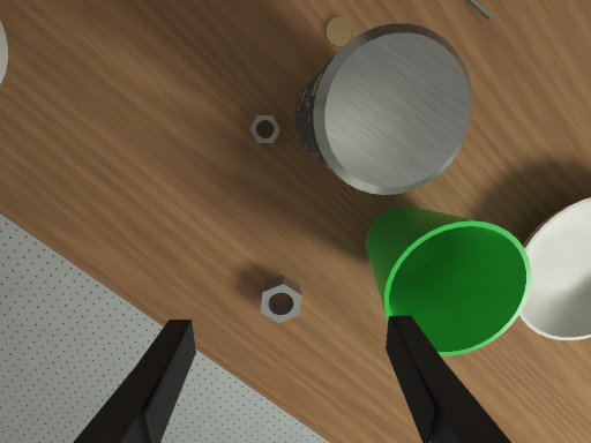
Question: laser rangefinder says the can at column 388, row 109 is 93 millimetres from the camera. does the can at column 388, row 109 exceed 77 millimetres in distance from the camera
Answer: yes

